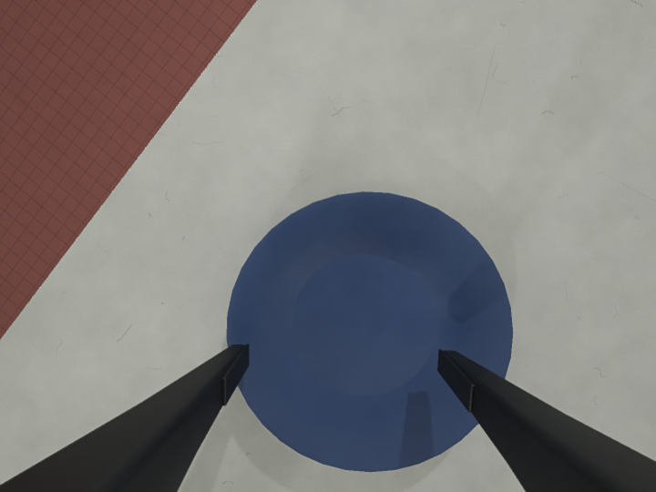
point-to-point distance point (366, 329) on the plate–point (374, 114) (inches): 5.2
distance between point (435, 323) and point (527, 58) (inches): 6.6
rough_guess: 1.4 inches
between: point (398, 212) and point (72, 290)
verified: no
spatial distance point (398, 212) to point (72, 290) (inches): 8.5
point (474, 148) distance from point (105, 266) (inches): 9.7
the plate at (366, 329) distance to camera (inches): 5.9
